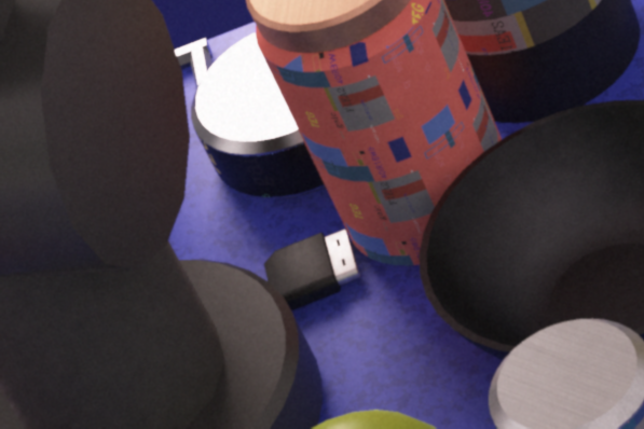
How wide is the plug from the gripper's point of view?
About 1.4 in
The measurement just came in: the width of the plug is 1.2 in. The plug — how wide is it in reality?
1.2 in
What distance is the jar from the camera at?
About 33 in
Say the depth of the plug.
About 35.6 in
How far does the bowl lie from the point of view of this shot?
About 34.6 in
